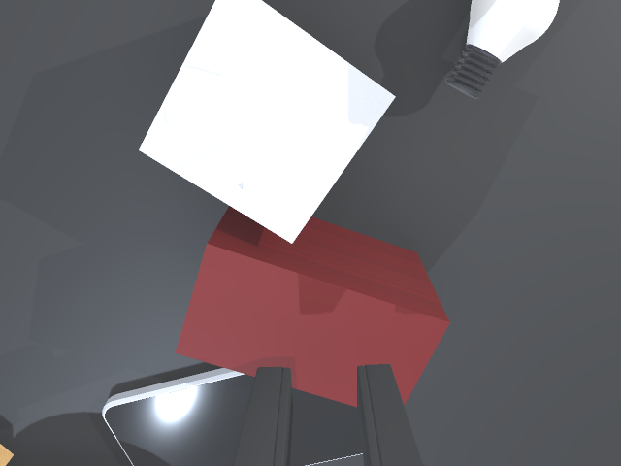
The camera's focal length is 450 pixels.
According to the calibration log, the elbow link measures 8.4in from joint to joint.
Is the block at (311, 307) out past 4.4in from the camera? Yes.
